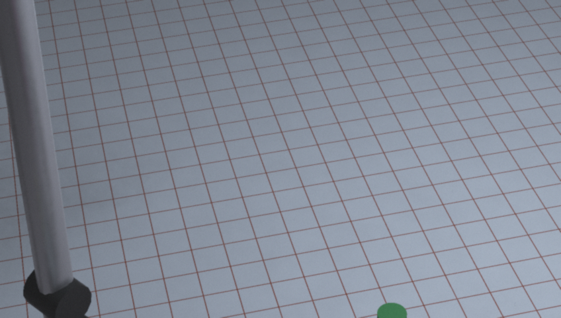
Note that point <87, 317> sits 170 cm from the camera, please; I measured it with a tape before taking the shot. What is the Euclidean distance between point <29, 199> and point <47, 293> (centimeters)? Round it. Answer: 16
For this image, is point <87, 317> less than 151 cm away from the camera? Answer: No.
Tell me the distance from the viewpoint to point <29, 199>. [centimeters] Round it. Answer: 150
